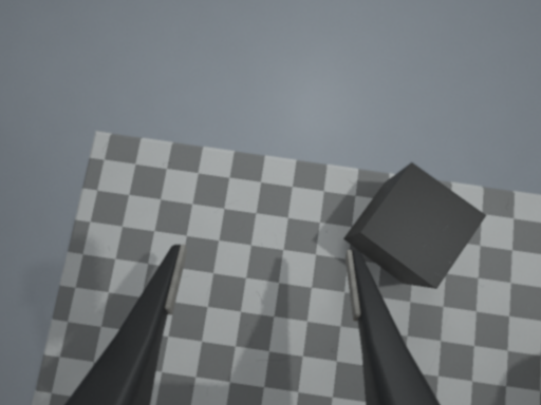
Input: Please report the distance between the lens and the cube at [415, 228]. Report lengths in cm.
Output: Roughly 16.3 cm.
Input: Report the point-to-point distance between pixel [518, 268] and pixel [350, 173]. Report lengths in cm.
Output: Around 11 cm, point to point.
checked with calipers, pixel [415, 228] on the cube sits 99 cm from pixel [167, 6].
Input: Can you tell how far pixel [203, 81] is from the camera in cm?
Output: The depth is 90.3 cm.
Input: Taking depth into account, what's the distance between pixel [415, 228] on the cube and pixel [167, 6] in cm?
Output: The answer is 99 cm.
